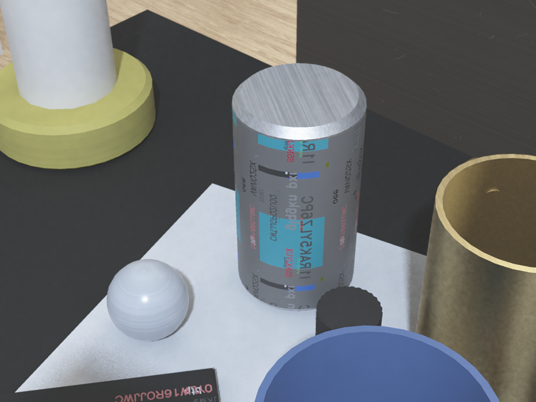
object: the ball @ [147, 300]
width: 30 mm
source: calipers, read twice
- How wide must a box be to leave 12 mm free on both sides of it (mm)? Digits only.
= 54
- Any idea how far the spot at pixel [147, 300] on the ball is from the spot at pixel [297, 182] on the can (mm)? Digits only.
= 69
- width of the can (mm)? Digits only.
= 46
